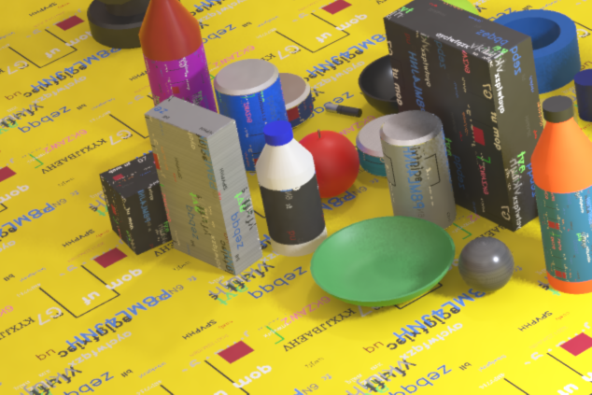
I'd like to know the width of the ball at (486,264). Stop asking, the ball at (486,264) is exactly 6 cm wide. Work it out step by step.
Actual size = 6.0 cm (as stated)
There's nothing to calculate: the width is 6.0 cm.
